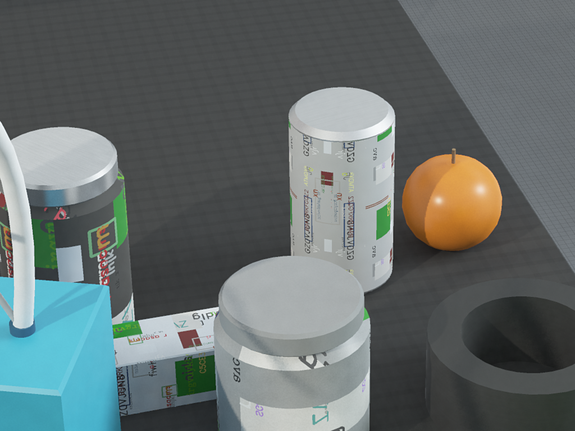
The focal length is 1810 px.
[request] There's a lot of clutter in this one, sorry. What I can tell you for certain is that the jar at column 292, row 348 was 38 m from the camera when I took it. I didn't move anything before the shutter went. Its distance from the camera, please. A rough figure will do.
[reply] I think there's been a mix-up: it looks like 38 inches, not 38 m.
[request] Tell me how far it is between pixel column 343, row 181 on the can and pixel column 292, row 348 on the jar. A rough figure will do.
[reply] 7 inches.
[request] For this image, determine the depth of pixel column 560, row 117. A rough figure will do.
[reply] 126 inches.
